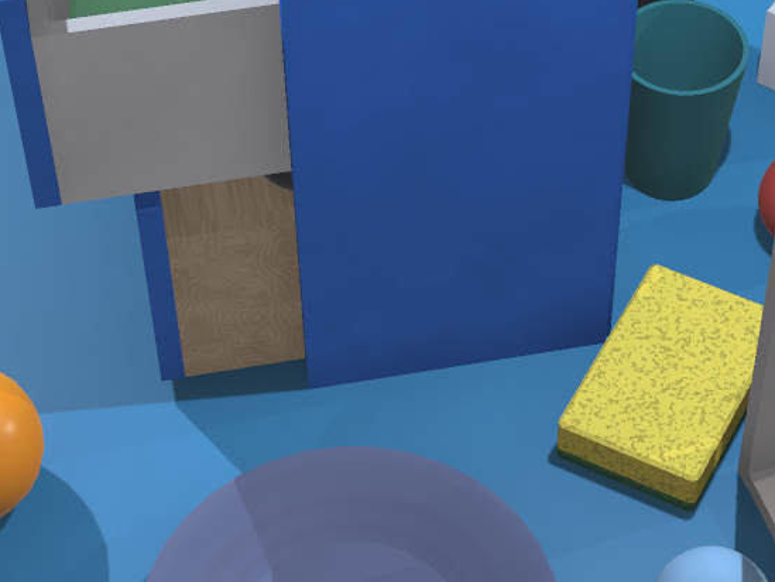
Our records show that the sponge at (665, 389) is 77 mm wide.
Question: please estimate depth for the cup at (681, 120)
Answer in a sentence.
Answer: In camera coordinates, the cup at (681, 120) has a depth of 1248 mm.

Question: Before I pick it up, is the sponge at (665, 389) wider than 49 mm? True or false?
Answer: True

